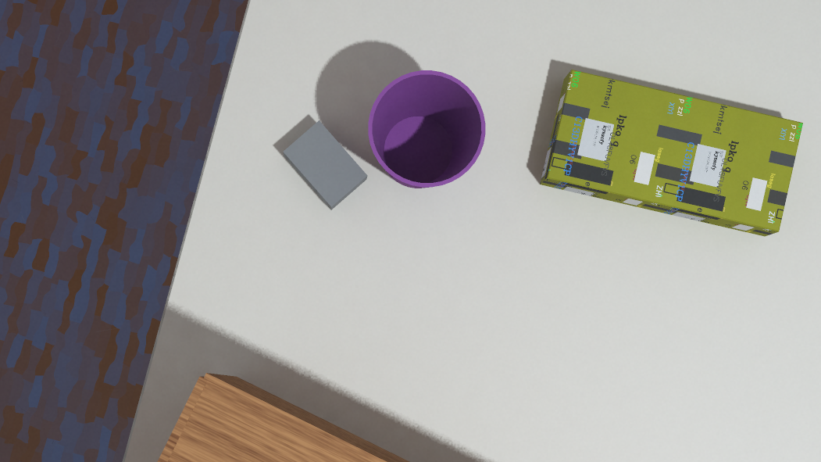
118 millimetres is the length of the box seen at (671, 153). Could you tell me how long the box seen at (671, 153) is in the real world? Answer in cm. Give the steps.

True span ~ 11.8 cm (your figure)
No estimate is needed, so the answer is 11.8 cm.
